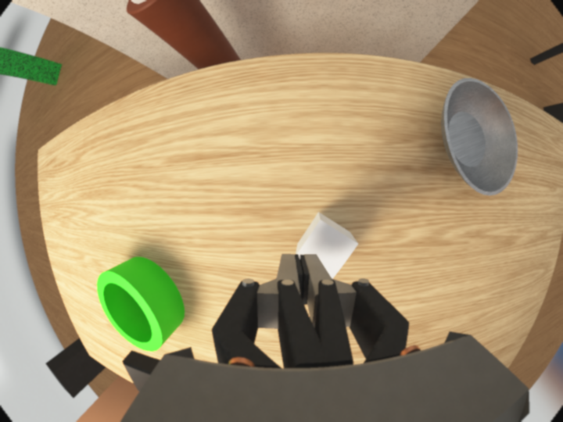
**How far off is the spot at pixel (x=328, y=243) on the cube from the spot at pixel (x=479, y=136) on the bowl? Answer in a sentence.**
A string stretched from the spot at pixel (x=479, y=136) on the bowl to the spot at pixel (x=328, y=243) on the cube would measure 18.4 centimeters.

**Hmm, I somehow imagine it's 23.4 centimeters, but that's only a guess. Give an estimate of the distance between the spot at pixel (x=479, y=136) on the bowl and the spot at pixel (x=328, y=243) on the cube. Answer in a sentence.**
The straight-line distance between the spot at pixel (x=479, y=136) on the bowl and the spot at pixel (x=328, y=243) on the cube is 18.4 centimeters.

